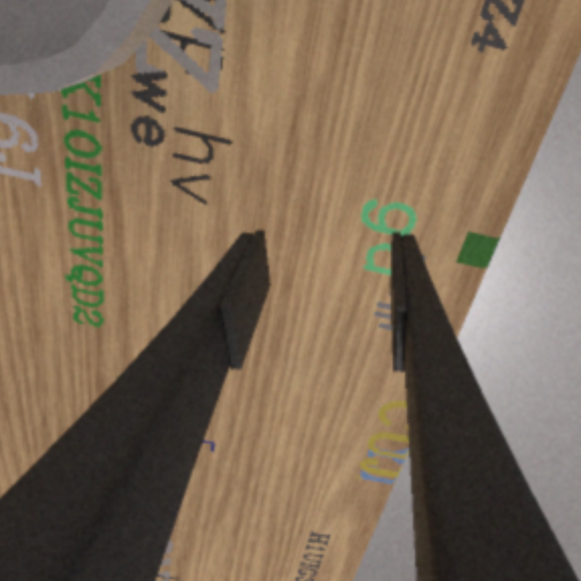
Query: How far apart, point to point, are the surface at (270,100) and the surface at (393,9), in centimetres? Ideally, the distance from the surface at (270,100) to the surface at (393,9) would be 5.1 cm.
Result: 4.1
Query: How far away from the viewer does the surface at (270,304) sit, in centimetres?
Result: 16.9
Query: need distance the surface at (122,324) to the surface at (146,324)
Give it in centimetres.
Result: 0.9
